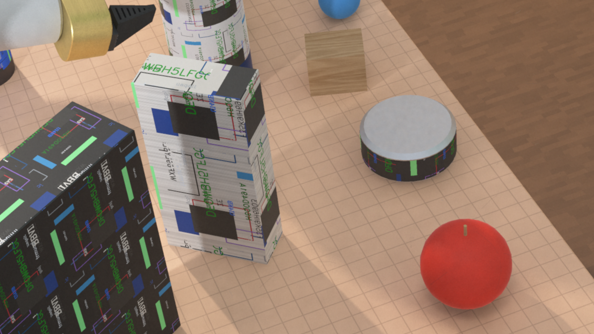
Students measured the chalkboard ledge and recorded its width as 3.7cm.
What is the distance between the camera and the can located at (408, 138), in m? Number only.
1.197

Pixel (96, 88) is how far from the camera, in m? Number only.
1.343

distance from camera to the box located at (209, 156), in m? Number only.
1.082

